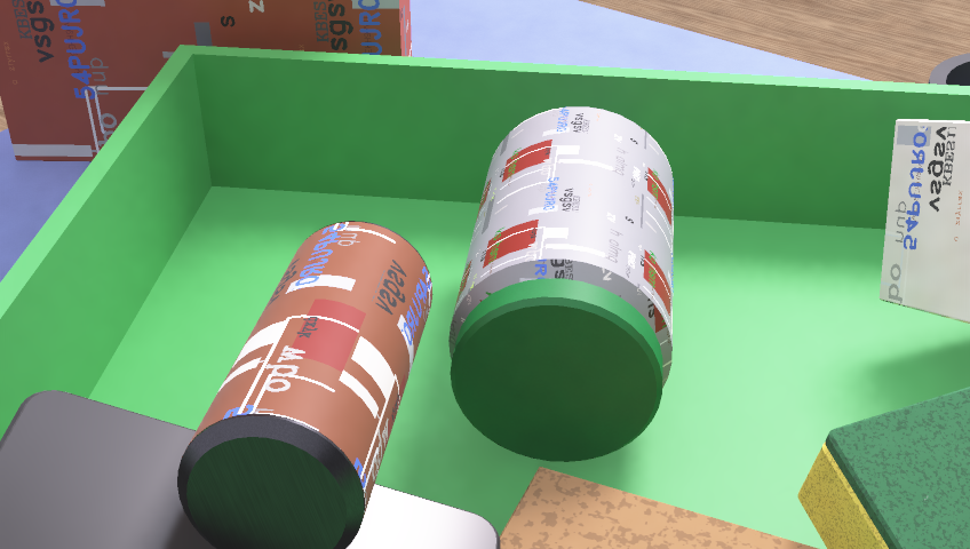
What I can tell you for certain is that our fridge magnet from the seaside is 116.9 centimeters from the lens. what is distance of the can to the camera About 35.4 centimeters
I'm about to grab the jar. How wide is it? About 7.7 centimeters
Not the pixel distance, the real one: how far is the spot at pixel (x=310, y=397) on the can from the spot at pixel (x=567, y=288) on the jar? About 11.3 centimeters
